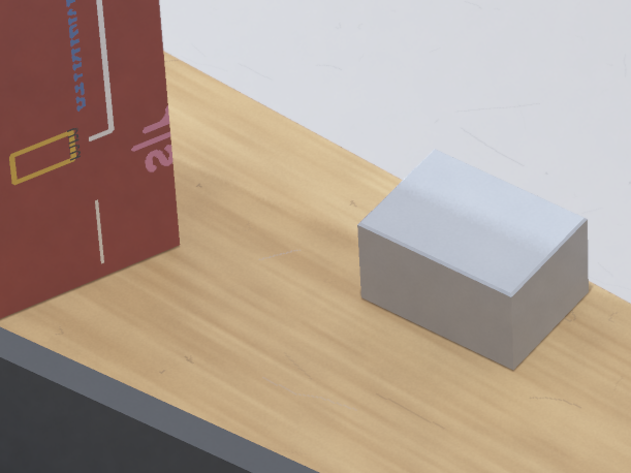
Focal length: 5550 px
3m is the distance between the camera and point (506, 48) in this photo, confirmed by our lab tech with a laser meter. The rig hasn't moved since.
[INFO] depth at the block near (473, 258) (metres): 1.6
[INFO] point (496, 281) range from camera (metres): 1.6
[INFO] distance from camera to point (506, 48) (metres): 3
